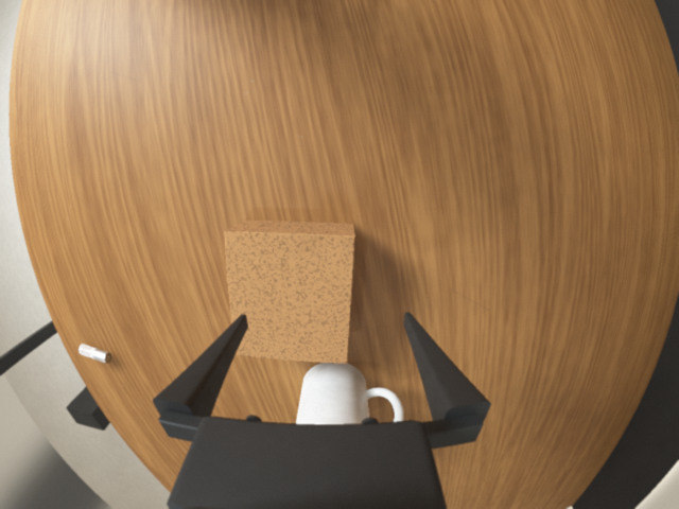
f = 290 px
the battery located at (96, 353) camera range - 319 mm
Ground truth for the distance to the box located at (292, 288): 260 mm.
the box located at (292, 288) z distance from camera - 260 mm
